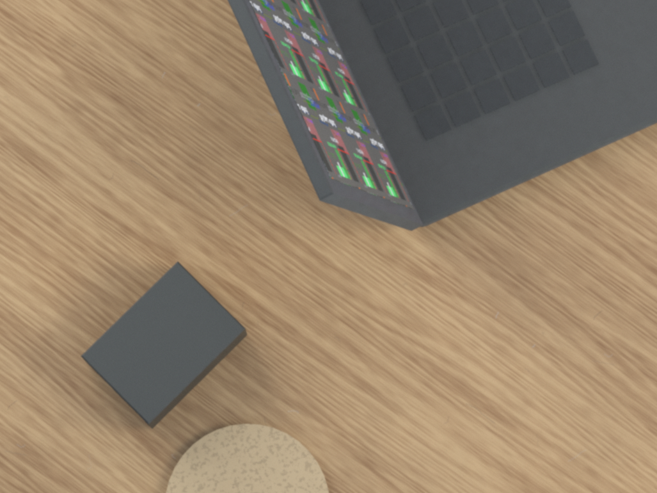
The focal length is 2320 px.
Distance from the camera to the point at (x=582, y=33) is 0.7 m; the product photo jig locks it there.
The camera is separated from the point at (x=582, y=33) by 0.7 m.
